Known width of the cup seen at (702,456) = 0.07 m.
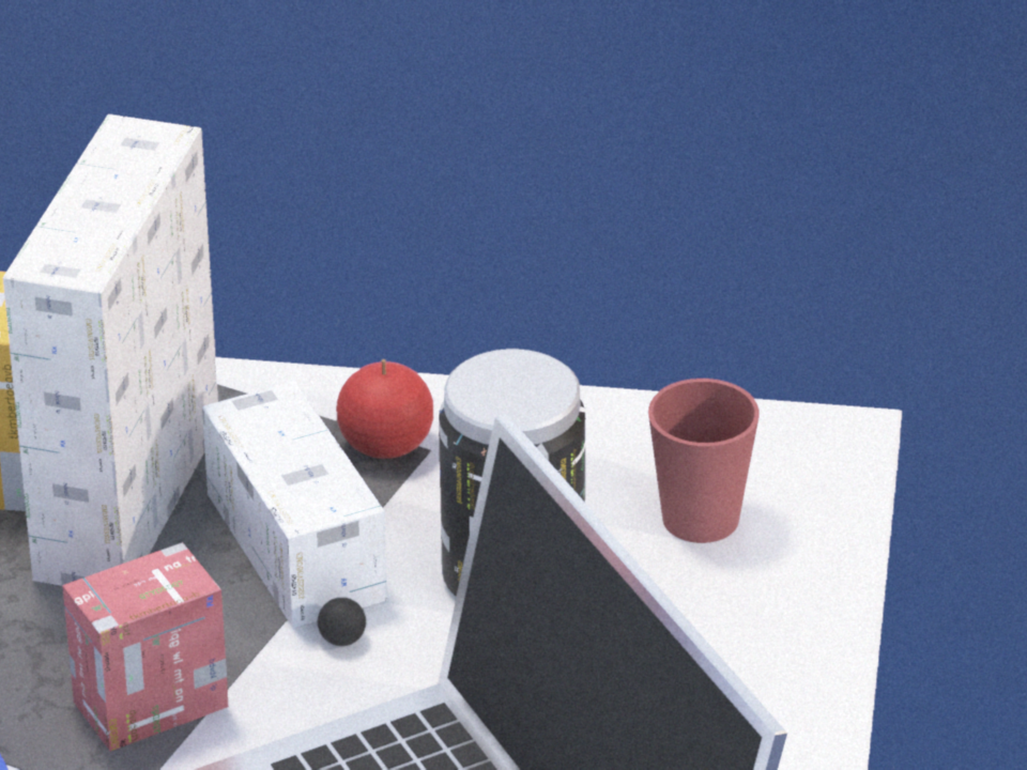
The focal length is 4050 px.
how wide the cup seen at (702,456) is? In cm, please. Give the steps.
Physical size = 7.0 cm (from the question)
No estimate is needed, so the answer is 7.0 cm.
